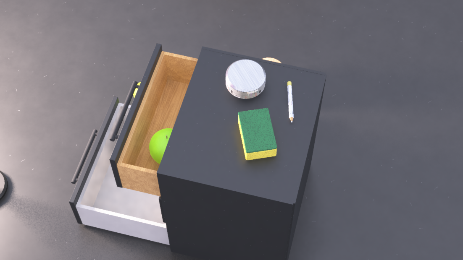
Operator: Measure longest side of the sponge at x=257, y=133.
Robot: 10 cm
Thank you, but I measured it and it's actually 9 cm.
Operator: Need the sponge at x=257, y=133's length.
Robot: 9 cm
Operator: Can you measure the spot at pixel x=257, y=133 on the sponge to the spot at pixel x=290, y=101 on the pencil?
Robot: 11 cm
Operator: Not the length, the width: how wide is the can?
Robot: 7 cm
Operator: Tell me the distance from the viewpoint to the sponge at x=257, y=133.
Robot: 135 cm
